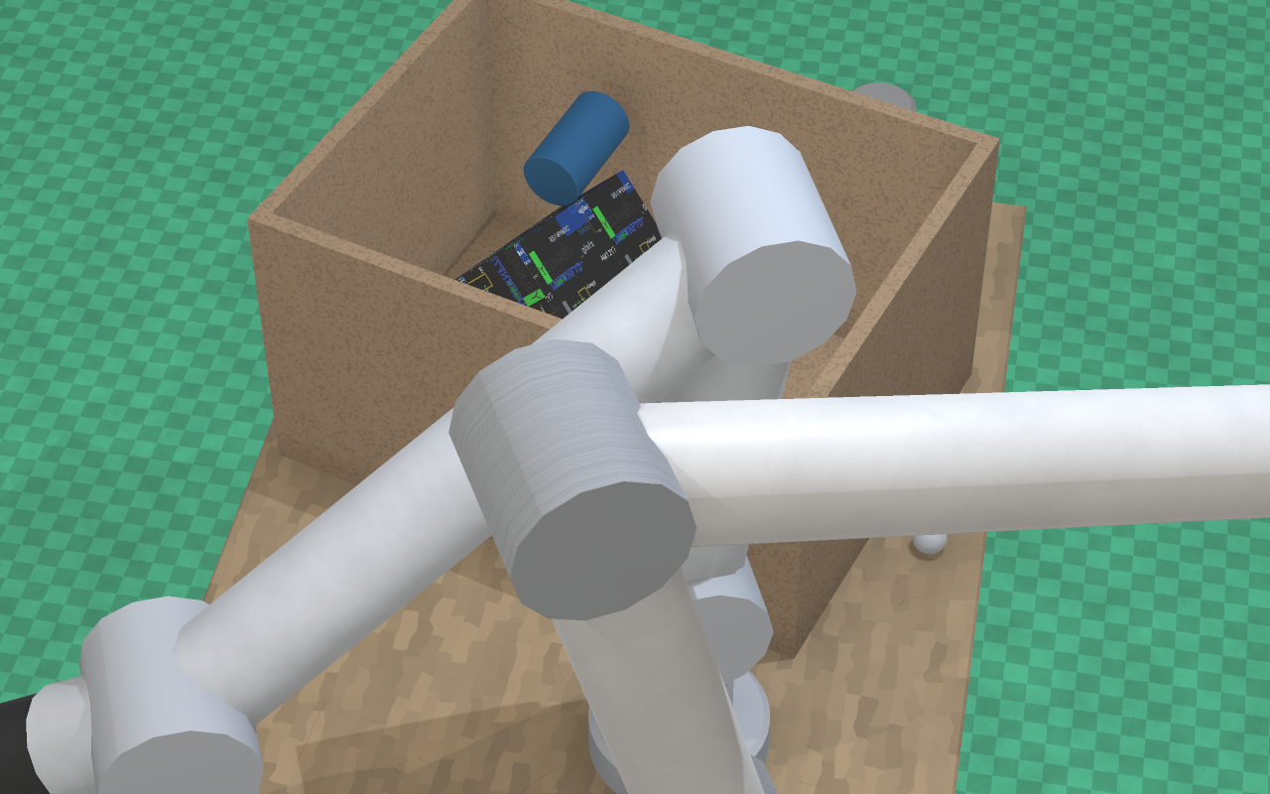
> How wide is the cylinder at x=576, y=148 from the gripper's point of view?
about 0.04 m
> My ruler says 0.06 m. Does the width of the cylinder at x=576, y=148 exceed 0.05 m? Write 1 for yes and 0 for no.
1
